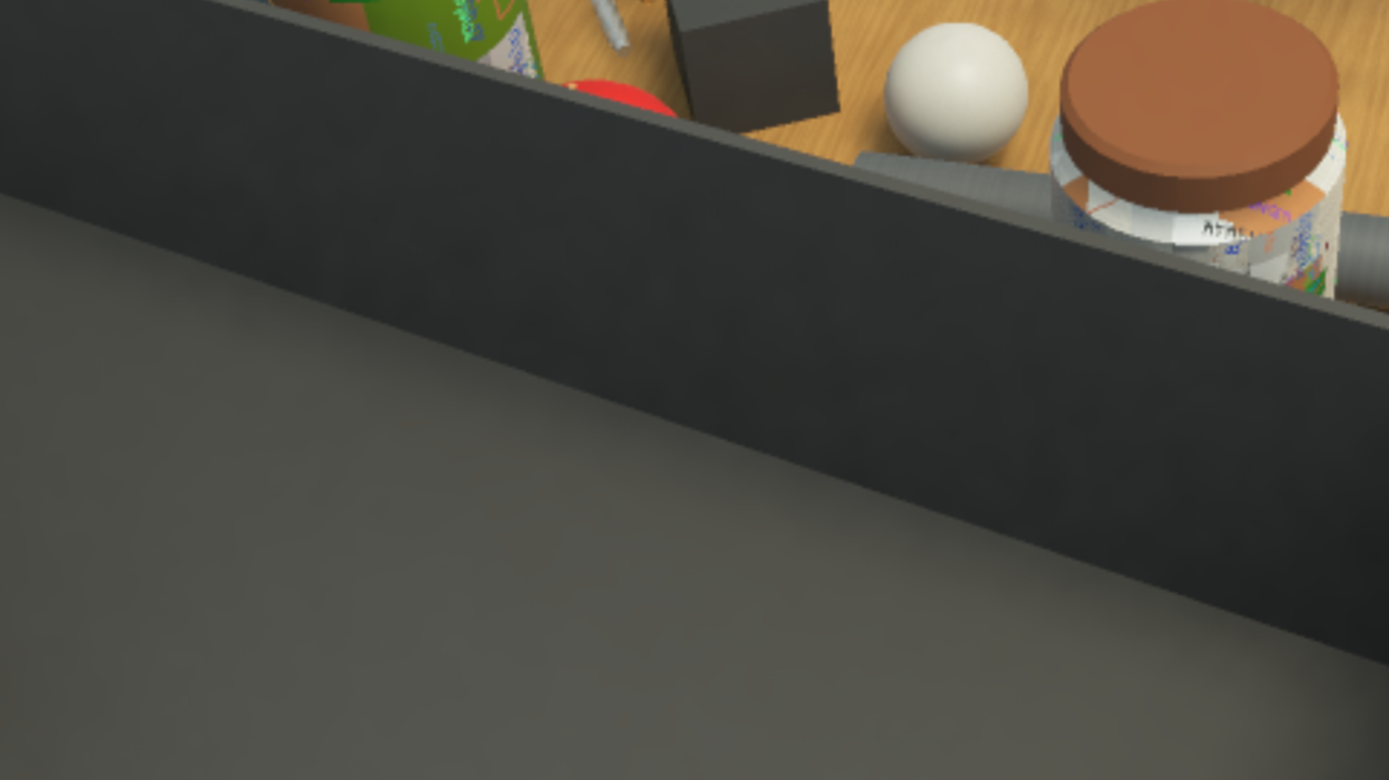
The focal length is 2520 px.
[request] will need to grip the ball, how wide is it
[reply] 4.1 cm
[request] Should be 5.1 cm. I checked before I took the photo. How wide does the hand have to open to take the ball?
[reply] 5.1 cm
